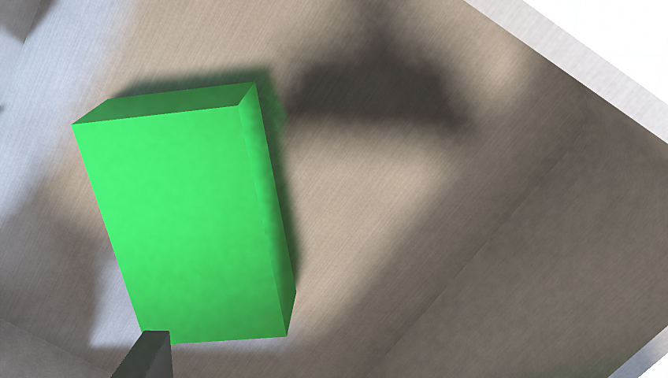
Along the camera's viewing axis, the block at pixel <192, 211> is 166mm out.
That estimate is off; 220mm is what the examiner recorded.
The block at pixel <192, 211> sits 220mm from the camera.
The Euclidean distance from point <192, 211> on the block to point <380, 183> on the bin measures 76mm.
